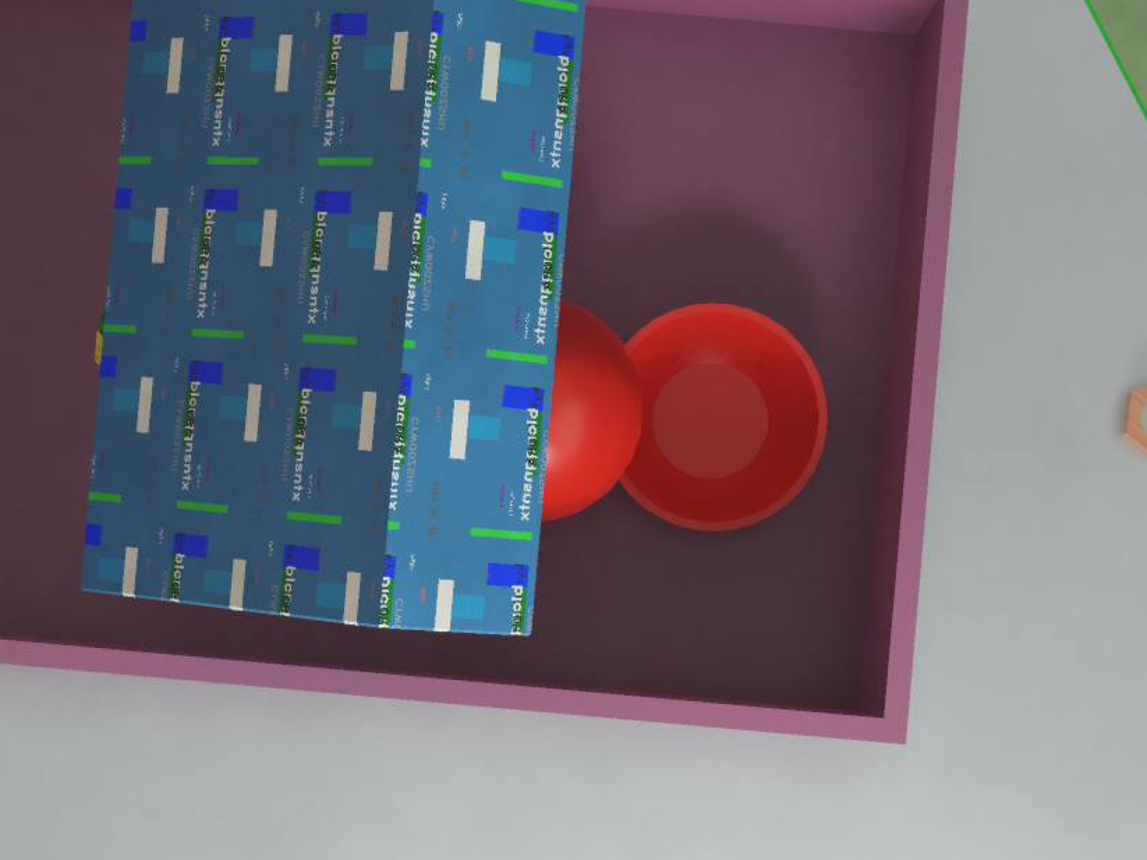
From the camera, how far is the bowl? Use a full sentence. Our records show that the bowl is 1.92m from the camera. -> The depth of the bowl is 1.92m.
